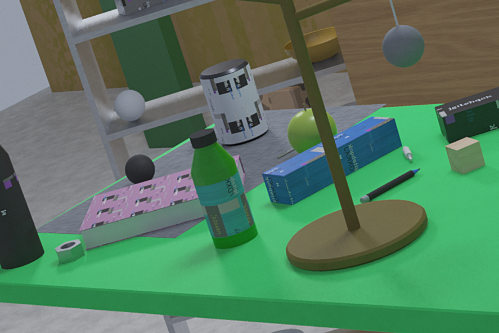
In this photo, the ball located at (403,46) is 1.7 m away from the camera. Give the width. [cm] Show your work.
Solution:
Depth ≈ 170.0 cm, as given
Edge pixels: (382, 46), (424, 46)
Span in the image = 424 - 382 = 42 px
Focal length ≈ 1430 px
Real span = depth × span in the image / focal length = 170.0 × 42 / 1430 = 5.0 cm
